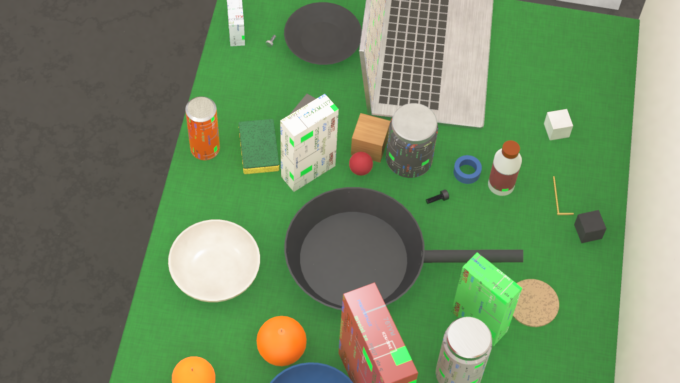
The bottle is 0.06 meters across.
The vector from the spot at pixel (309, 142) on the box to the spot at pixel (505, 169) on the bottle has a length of 0.44 meters.
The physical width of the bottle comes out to 0.06 meters.
